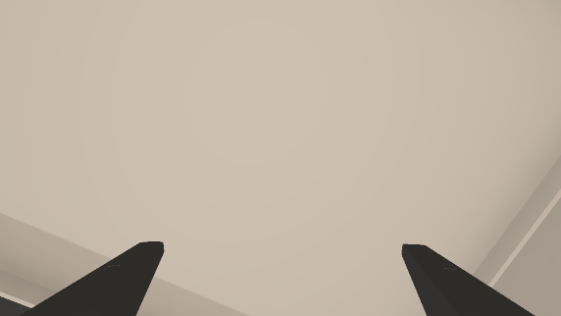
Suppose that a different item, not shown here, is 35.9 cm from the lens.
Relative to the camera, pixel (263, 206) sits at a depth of 17.1 cm.
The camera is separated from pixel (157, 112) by 16 cm.
